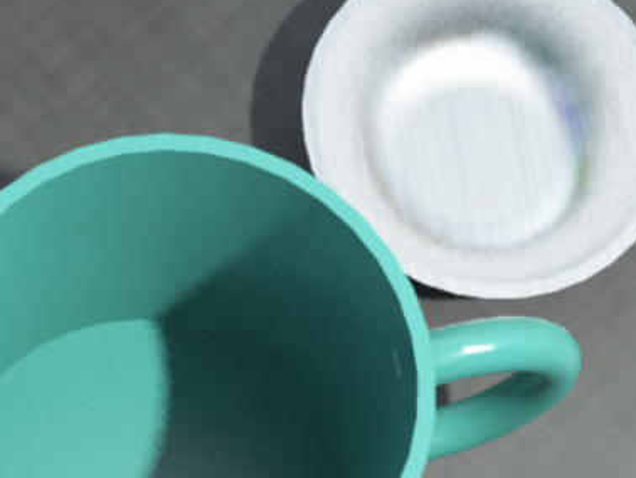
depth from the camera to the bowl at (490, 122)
Maybe 57.1 centimeters.
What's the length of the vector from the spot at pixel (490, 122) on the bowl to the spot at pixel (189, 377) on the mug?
~8.9 centimeters
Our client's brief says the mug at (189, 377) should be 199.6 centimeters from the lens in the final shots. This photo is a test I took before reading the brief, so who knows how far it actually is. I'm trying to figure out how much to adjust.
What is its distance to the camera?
About 54.4 centimeters from the camera.
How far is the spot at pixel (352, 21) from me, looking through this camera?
Around 55.4 centimeters.
